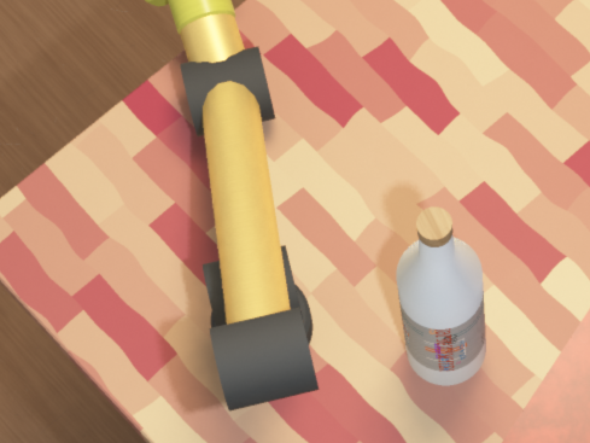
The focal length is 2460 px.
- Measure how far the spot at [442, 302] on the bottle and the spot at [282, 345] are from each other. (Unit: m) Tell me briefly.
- The spot at [442, 302] on the bottle and the spot at [282, 345] are 0.16 metres apart.
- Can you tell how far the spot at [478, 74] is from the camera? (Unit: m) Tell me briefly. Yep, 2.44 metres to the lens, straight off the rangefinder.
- The range from the camera to the spot at [478, 74] is 2.44 metres.
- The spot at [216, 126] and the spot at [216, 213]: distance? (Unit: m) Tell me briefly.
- The spot at [216, 126] and the spot at [216, 213] are 0.12 metres apart.
